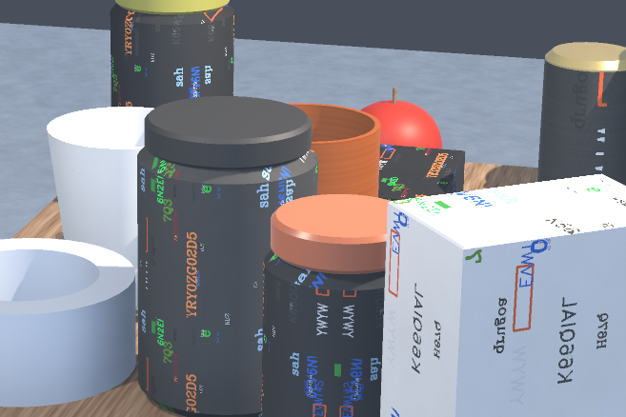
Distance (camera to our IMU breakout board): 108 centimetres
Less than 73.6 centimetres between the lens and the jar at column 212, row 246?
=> No.
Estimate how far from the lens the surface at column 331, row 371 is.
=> Roughly 77.8 centimetres.
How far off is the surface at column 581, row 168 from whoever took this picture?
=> Roughly 110.7 centimetres.
